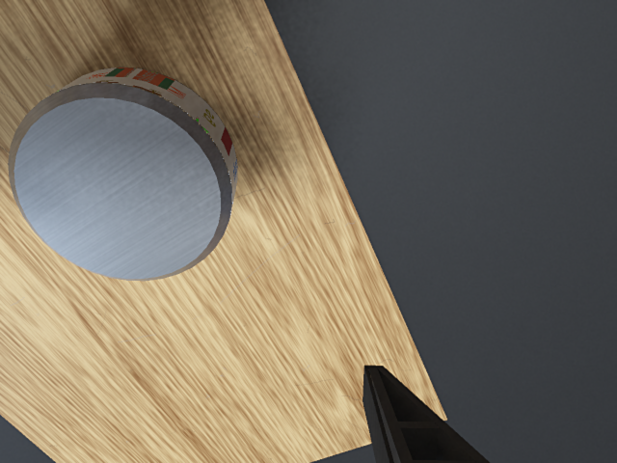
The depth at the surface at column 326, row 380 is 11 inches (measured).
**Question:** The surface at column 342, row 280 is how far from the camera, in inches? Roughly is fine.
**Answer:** roughly 10 inches

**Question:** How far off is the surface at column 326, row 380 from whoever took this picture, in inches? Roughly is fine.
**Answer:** 11 inches

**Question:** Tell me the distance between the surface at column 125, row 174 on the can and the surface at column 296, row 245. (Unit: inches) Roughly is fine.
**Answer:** roughly 3 inches

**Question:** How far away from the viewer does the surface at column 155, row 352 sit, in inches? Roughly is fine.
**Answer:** roughly 10 inches

